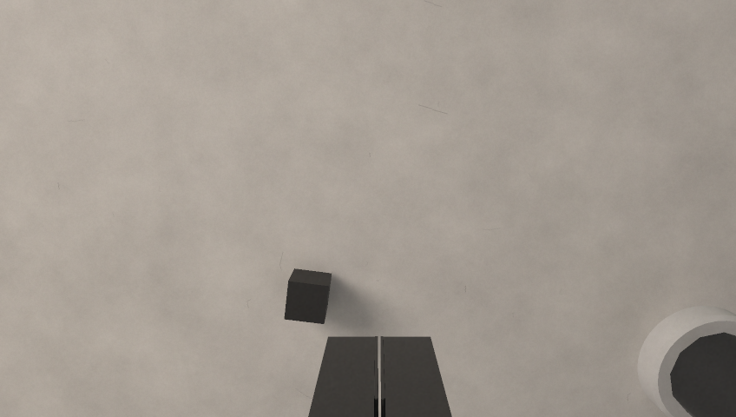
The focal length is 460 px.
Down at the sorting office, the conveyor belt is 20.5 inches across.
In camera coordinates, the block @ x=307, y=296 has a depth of 12.2 inches.
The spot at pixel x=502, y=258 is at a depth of 13.2 inches.
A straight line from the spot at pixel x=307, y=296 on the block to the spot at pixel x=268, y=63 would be 6.2 inches long.
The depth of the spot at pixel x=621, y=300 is 13.4 inches.
